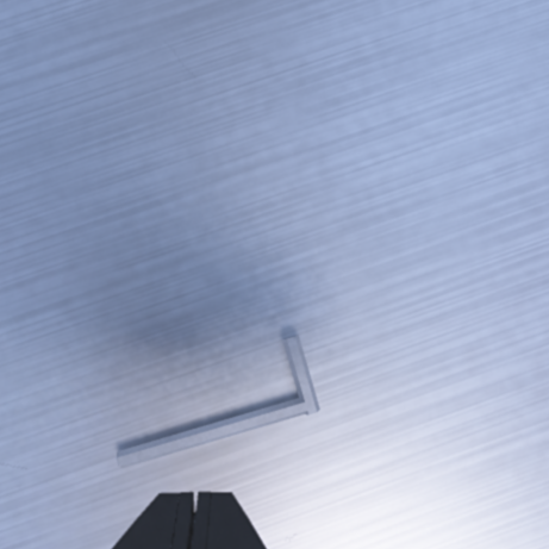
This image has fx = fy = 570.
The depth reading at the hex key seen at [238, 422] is 5.3 inches.
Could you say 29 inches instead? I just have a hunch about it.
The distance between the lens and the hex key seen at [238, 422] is 5.3 inches.
